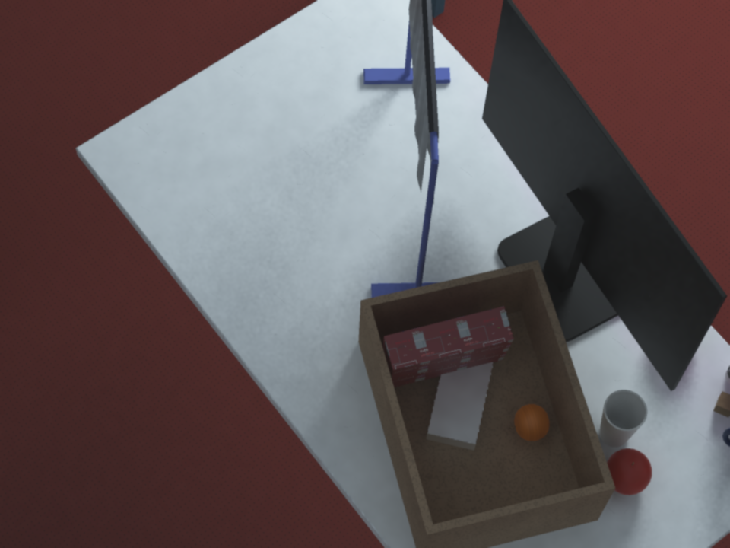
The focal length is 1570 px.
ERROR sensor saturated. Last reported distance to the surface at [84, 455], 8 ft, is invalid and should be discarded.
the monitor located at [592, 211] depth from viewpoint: 8.2 ft
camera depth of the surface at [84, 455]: 11.1 ft
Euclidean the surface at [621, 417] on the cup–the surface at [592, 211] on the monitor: 1.2 ft
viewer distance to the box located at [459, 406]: 8.6 ft
